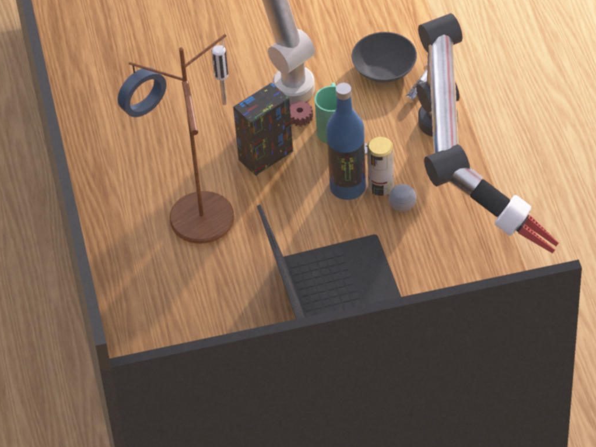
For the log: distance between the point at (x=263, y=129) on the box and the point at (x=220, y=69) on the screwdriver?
Approx. 1 ft

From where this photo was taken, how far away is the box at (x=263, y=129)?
Approx. 15.7 ft

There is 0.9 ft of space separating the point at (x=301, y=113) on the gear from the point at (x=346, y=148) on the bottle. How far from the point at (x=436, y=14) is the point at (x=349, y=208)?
Approx. 4.8 ft

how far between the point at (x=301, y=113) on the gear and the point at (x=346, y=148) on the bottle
0.9 ft

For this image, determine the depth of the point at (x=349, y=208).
Approx. 15.4 ft

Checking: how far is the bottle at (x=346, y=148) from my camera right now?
Approx. 15 ft

